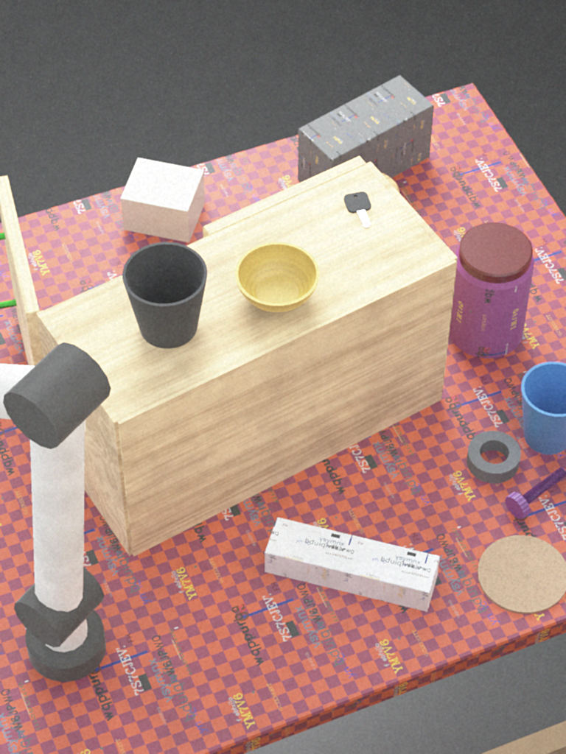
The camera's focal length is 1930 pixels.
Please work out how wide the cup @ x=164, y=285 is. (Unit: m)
0.07 m

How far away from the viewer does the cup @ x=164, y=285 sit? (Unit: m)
1.92 m

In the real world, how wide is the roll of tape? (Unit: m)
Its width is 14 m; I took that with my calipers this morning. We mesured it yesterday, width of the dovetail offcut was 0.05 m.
Roughly 0.06 m. The 14 m figure must have the wrong number or unit.

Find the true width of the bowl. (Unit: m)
0.08 m

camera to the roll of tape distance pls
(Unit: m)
2.08 m

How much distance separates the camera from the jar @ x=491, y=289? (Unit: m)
2.1 m

